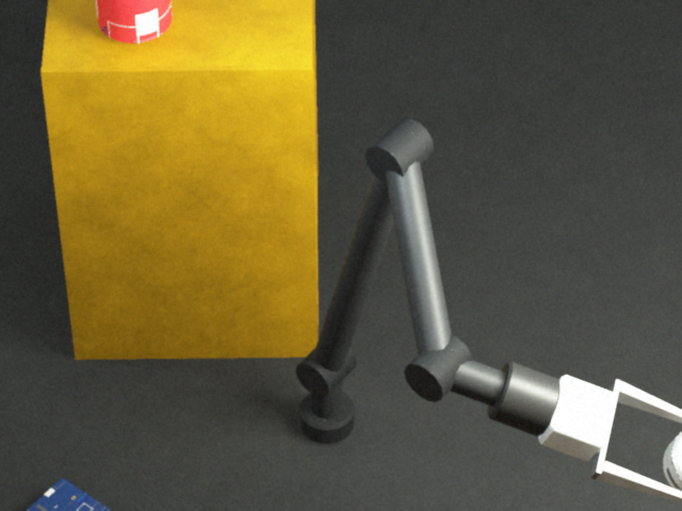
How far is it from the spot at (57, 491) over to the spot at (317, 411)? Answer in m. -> 0.34m
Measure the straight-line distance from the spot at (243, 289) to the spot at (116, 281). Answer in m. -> 0.16m
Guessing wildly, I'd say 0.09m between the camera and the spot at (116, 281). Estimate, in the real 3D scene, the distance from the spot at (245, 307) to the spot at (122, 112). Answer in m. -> 0.37m
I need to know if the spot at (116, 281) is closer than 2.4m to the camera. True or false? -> false
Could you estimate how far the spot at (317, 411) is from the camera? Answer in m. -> 3.43m
